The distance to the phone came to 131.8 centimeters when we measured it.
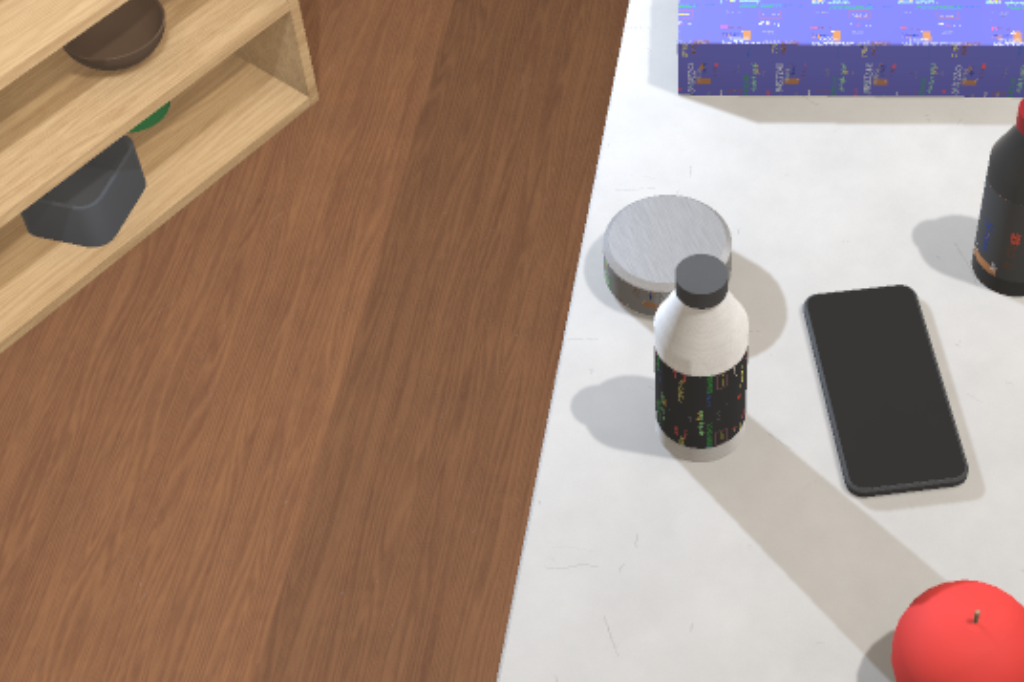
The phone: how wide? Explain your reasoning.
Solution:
Depth ≈ 131.8 cm (as stated)
Edges: (825, 404), (941, 377)
Apparent size = √((941 − 825)² + (404 − 377)²) = 119 px
Focal length ≈ 1810 px
Physical size = depth × apparent size ÷ focal length = 131.8 × 119 ÷ 1810 = 8.7 cm
